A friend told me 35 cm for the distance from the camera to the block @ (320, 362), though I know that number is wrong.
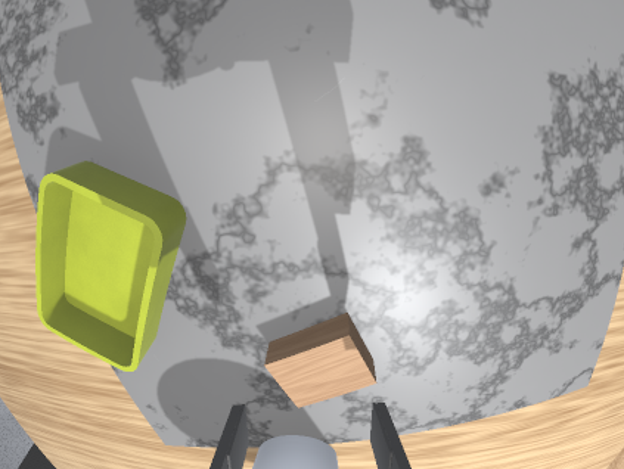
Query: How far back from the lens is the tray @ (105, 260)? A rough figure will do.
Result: Approx. 17 cm
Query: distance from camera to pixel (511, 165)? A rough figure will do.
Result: Approx. 14 cm
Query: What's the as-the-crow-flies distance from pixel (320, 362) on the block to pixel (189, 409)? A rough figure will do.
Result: Approx. 12 cm
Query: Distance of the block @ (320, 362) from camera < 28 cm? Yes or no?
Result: Yes
